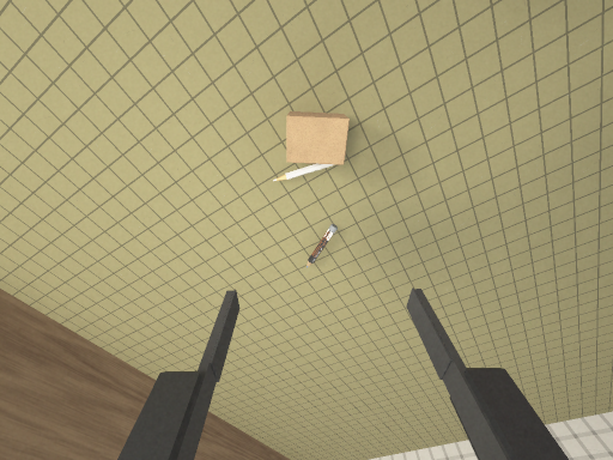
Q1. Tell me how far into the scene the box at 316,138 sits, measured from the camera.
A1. It's 24.2 centimetres away.

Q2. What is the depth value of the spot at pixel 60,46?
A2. The spot at pixel 60,46 sits about 24.3 centimetres away.

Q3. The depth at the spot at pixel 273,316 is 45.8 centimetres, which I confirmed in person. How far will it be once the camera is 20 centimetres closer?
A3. Going by the figure you gave, it's 25.8 centimetres.

